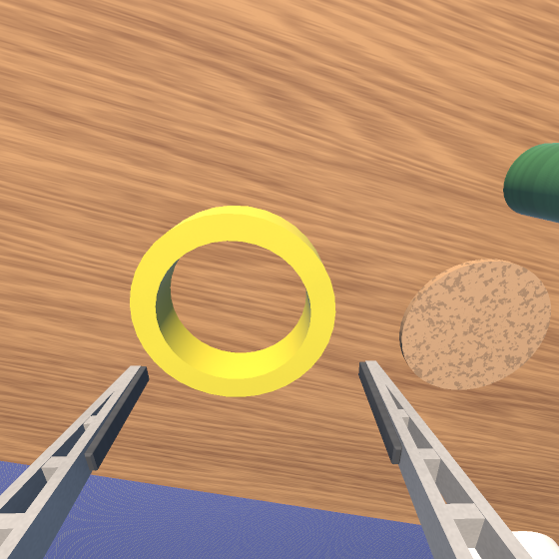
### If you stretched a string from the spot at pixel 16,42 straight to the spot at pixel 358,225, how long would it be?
17 cm

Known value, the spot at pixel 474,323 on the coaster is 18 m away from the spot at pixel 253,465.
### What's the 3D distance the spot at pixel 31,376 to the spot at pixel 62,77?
17 cm

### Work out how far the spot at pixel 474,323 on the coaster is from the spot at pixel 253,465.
18 m can't be right. It looks like about 18 cm.

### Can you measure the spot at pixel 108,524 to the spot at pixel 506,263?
182 cm

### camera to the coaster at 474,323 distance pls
18 cm

